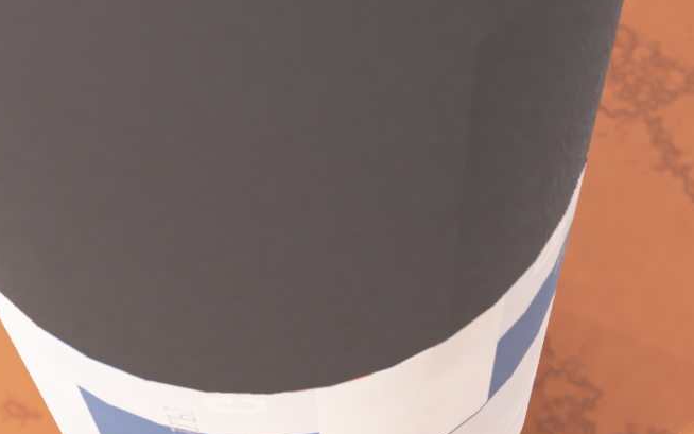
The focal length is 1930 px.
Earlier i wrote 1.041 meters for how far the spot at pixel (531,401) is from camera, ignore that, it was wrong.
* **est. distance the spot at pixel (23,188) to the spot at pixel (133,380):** 0.055 meters
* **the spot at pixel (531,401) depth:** 0.396 meters
